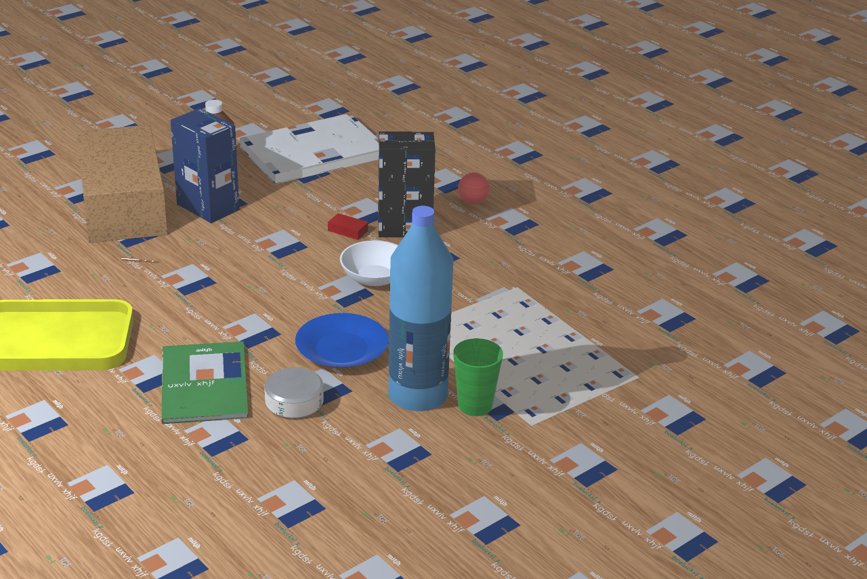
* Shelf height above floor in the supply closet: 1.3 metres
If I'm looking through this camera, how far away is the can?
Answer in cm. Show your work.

True span: about 8.2 cm
Opposite edges: (265, 392), (322, 392)
Span in the image = 322 - 265 = 57 px
Focal length: about 1480 px
Depth = focal length * true span / span in the image = 1480 * 8.2 / 57 = 212.9 cm
